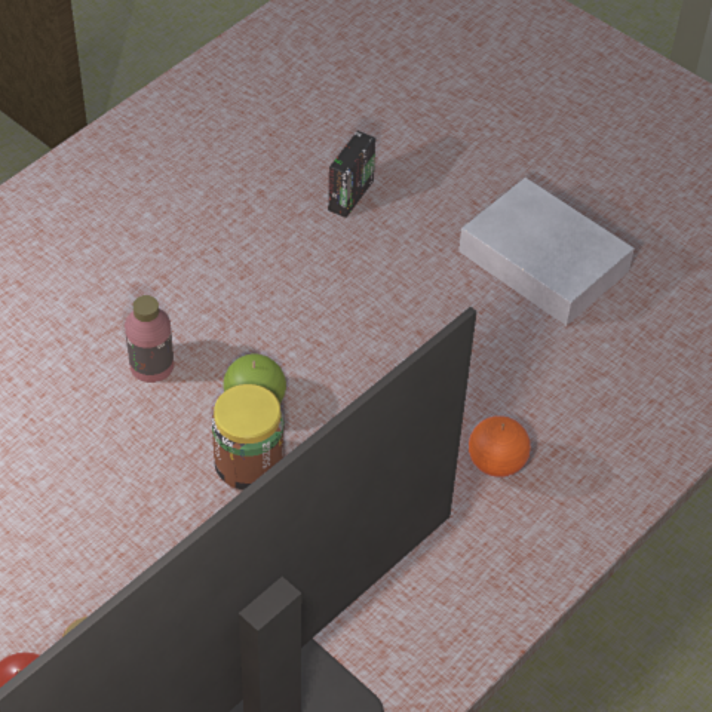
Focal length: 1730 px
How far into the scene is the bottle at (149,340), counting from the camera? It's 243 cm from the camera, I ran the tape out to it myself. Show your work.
Depth: about 243.0 cm, as given
There's nothing to calculate: the depth is 243.0 cm.
